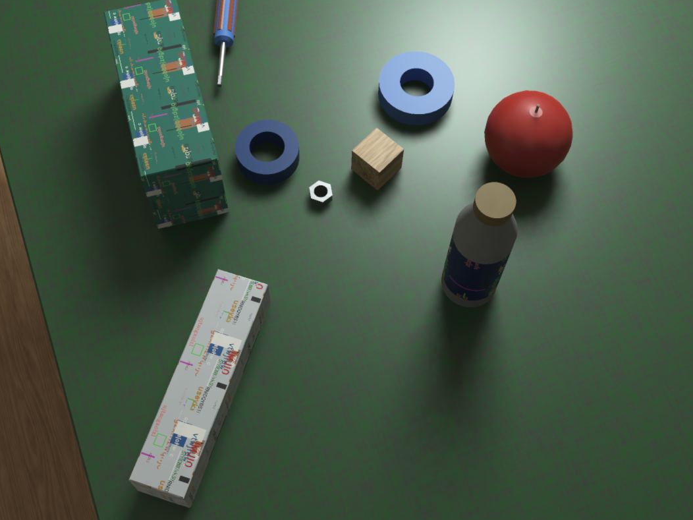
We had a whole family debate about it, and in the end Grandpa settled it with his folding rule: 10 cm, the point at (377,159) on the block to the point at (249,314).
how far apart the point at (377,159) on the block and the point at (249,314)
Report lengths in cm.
10 cm.

